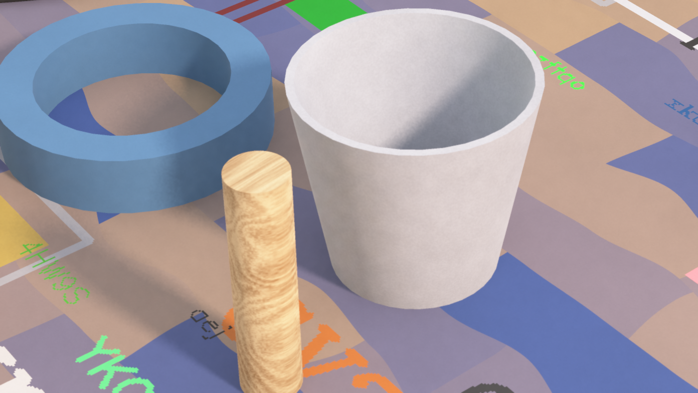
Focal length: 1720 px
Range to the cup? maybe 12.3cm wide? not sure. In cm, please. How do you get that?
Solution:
True size: about 7.7 cm
Endpoints: (294, 124), (518, 184)
Size in pixels = sqrt((518 - 294)^2 + (184 - 124)^2) = 232 px
Distance = focal length * true size / size in pixels = 1720 * 7.7 / 232 = 57.1 cm
